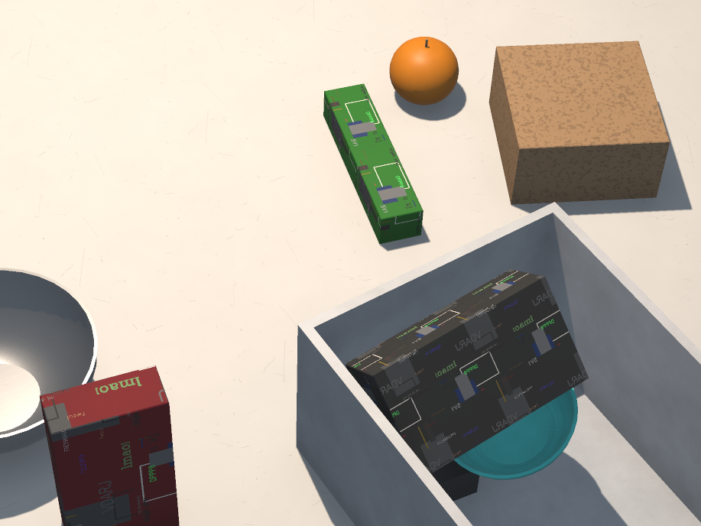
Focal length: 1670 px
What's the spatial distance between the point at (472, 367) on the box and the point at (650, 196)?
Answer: 0.44 meters
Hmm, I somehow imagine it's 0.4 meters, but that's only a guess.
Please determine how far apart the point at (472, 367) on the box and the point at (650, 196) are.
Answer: 0.44 meters
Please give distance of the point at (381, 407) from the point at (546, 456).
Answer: 0.17 meters
